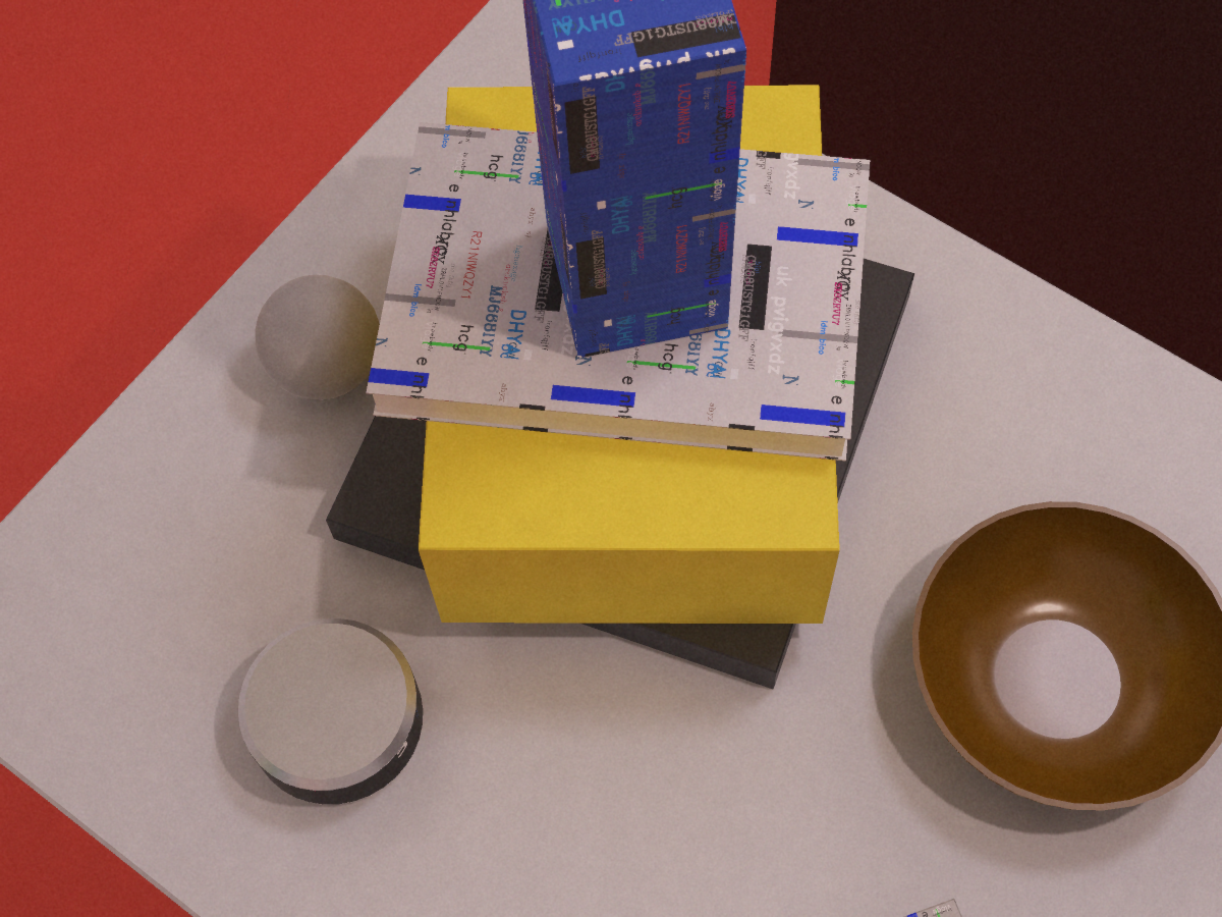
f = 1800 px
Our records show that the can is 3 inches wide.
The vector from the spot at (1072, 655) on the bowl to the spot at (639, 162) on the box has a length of 13.1 inches.
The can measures 3 inches across.
